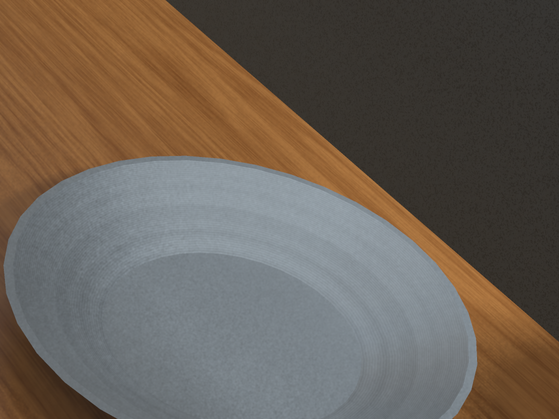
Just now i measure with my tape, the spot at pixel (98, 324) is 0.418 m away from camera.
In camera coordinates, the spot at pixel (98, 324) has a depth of 0.418 m.
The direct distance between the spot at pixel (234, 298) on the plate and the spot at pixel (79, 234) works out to 0.06 m.
